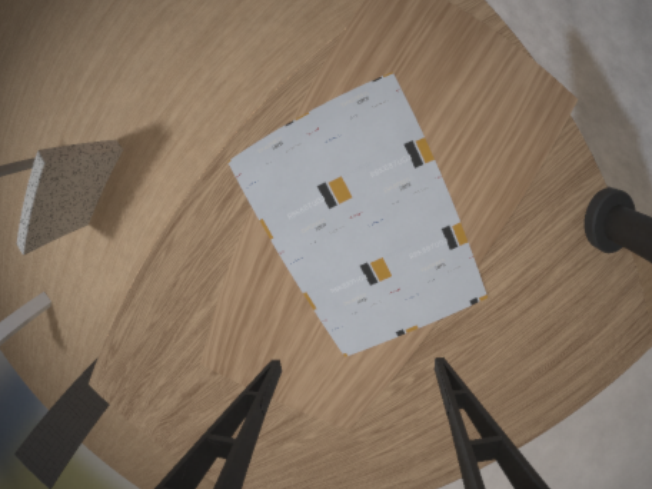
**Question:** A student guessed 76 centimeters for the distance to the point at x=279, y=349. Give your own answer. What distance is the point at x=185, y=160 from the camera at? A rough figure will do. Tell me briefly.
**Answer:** The point at x=185, y=160 has a depth from the camera of 120 centimeters.

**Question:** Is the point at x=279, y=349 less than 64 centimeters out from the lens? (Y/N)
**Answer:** Y

